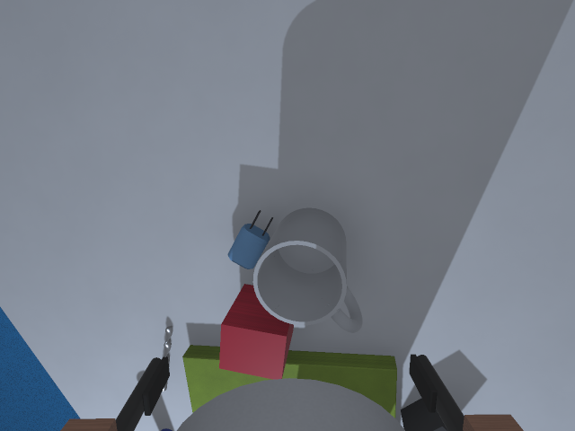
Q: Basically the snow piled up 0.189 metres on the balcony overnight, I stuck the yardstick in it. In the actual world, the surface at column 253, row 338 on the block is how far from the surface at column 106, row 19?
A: The direct distance between the surface at column 253, row 338 on the block and the surface at column 106, row 19 works out to 0.292 metres.
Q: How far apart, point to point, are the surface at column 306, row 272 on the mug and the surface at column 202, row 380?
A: The segment joining the surface at column 306, row 272 on the mug and the surface at column 202, row 380 has a length of 0.165 metres.
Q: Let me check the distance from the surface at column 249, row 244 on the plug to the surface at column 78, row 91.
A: Measured in 3D, the distance from the surface at column 249, row 244 on the plug to the surface at column 78, row 91 is 0.208 metres.
